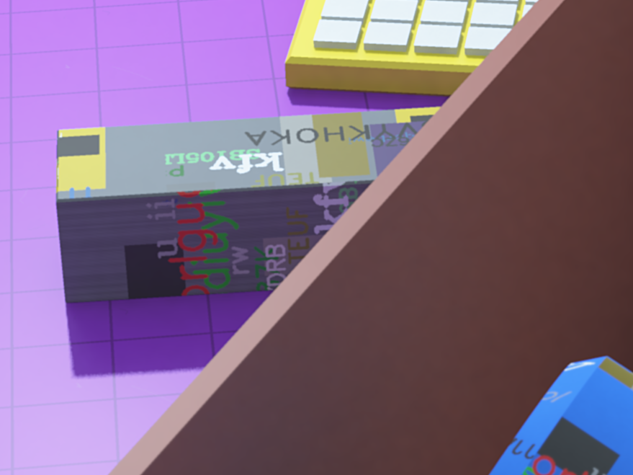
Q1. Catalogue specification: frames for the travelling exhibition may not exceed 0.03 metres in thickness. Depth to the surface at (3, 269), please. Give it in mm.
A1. I'd estimate 1048 mm.

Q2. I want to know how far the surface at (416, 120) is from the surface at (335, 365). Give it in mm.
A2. Looks like 298 mm.

